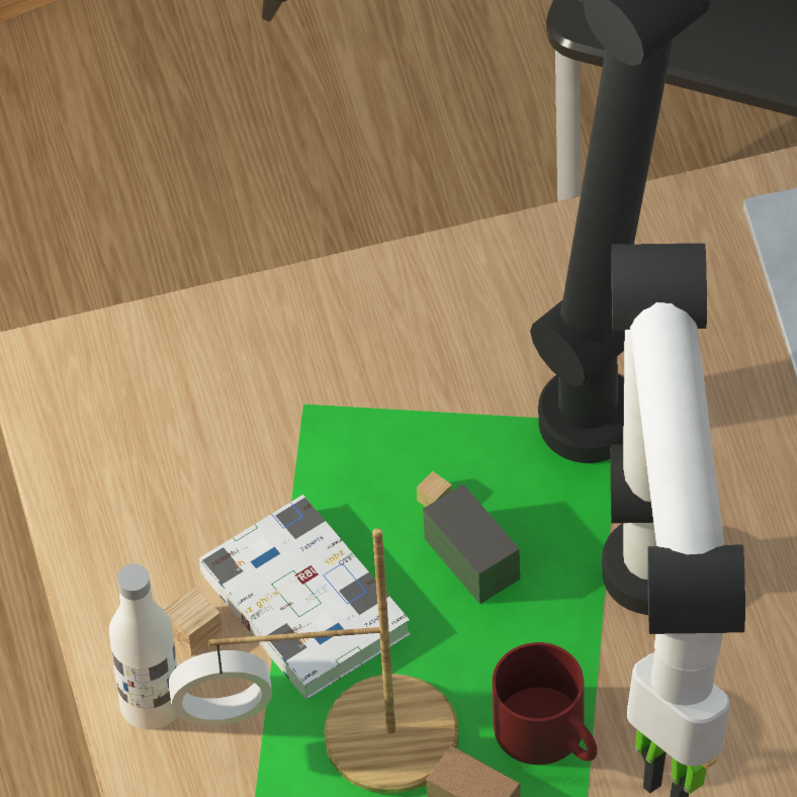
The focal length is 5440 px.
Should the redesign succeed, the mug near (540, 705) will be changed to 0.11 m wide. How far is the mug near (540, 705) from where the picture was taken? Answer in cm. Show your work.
Real size ≈ 8.6 cm
Edge pixels: (493, 706), (583, 700)
Size in pixels = sqrt((583 - 493)^2 + (706 - 700)^2) = 90 px
Depth = focal length * real size / size in pixels = 5440 * 8.6 / 90 = 519.8 cm
